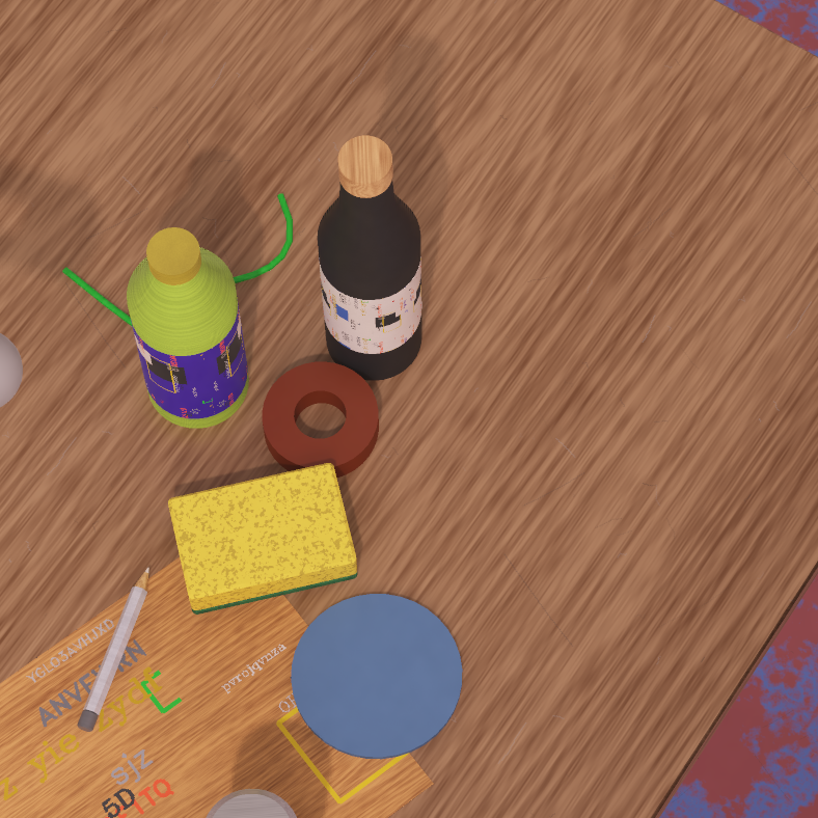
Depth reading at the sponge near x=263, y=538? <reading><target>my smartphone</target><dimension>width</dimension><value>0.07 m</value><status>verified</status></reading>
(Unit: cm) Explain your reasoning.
Actual size ≈ 7.1 cm
Endpoints: (250, 481), (276, 596)
Apparent size = √((276 - 250)² + (596 - 481)²) = 118 px
Focal length ≈ 2830 px
Distance = focal length × actual size / apparent size = 2830 × 7.1 / 118 = 170.3 cm
